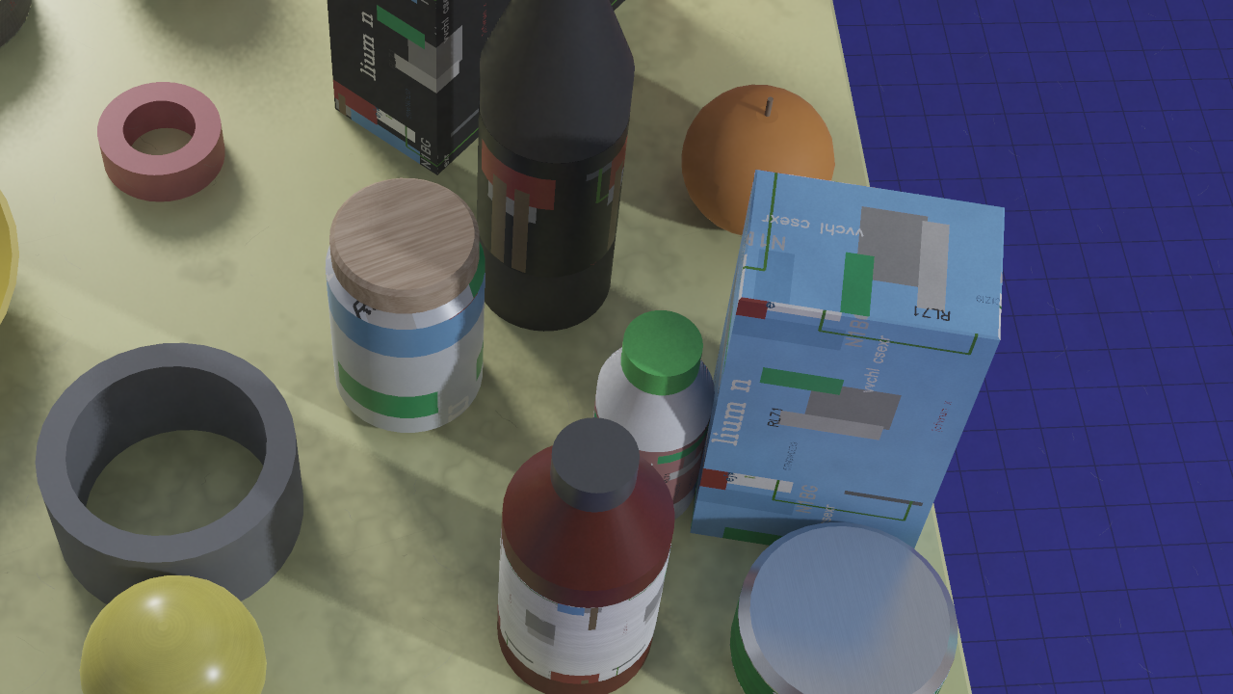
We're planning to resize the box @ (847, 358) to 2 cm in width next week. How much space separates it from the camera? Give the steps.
Physical size: about 9.3 cm
Opposite edges: (719, 350), (979, 391)
Apparent size = sqrt((979 - 719)^2 + (391 - 350)^2) = 263 px
Focal length: about 1960 px
Depth = focal length * physical size / apparent size = 1960 * 9.3 / 263 = 69.3 cm
